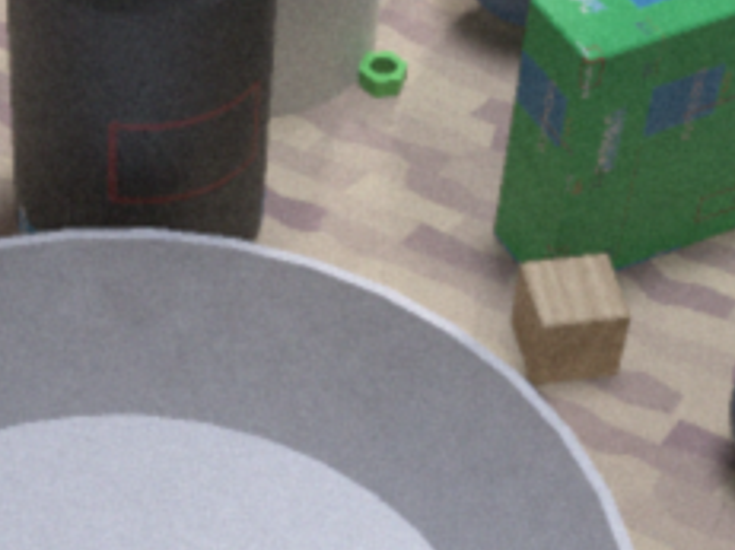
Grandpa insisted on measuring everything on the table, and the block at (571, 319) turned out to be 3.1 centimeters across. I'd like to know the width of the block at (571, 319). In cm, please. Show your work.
Actual span = 3.1 cm (as stated)
So the width is 3.1 cm.
